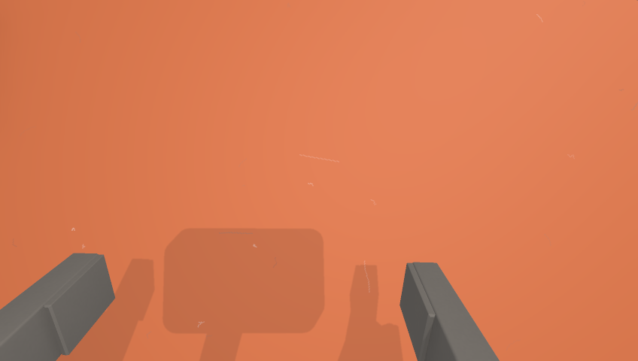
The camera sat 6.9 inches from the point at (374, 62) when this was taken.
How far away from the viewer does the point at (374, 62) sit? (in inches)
6.9 inches
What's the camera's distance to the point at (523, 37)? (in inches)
approximately 7 inches
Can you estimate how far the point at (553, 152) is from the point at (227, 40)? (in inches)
approximately 7.4 inches
